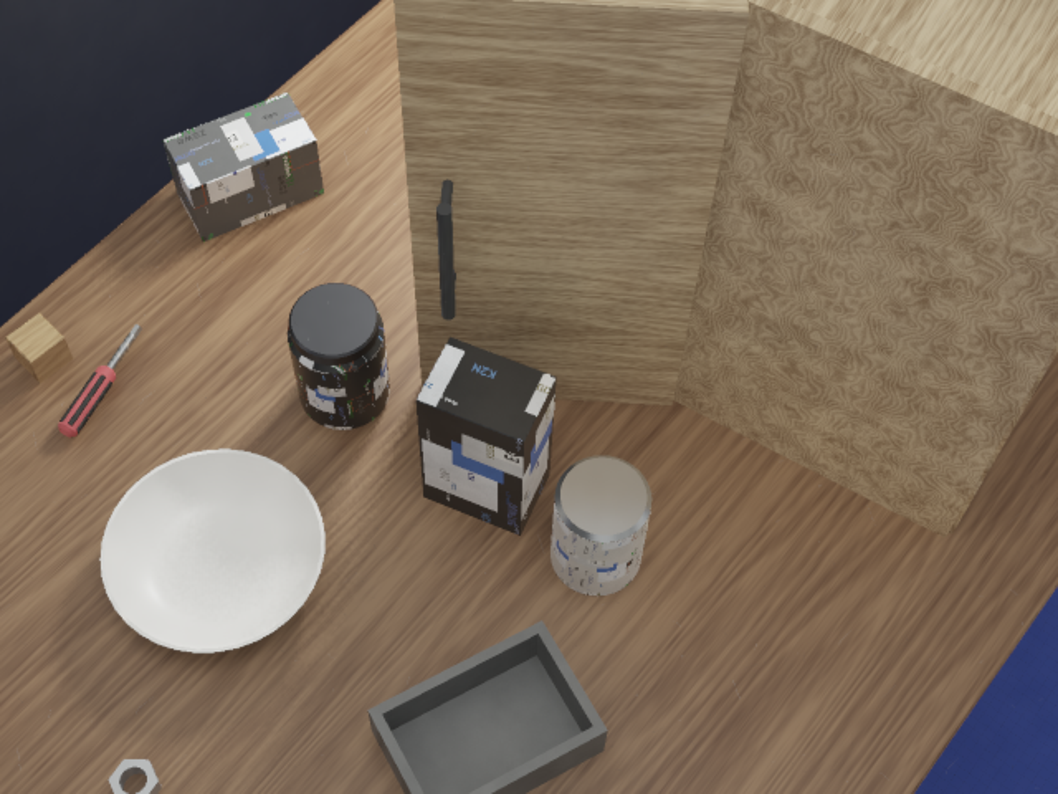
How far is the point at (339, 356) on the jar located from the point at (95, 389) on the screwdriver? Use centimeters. 24
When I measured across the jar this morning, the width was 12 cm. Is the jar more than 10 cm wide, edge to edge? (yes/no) yes
